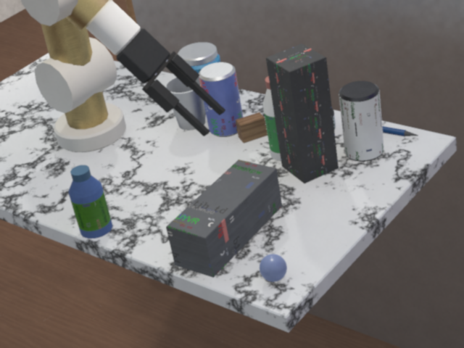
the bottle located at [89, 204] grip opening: 0.05 m.
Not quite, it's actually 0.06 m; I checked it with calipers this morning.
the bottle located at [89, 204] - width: 0.06 m.
